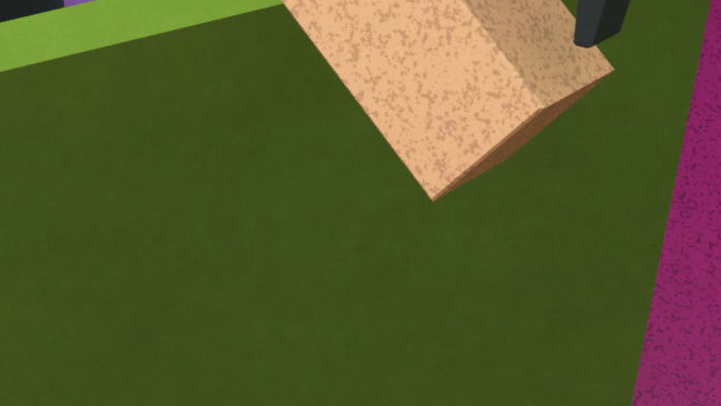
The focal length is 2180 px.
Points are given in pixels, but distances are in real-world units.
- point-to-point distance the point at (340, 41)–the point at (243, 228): 6.6 inches
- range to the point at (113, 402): 29.7 inches
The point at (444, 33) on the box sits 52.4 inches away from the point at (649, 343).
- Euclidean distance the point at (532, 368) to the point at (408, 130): 11.7 inches
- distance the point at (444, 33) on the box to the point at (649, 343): 52.4 inches
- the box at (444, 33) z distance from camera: 21.4 inches
